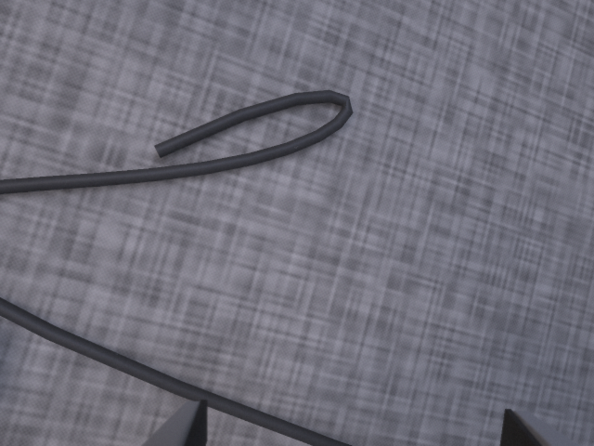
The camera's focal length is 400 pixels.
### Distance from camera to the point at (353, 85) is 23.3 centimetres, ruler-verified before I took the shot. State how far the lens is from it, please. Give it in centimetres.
23.3 cm

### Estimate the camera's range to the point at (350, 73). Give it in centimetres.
23.3 cm

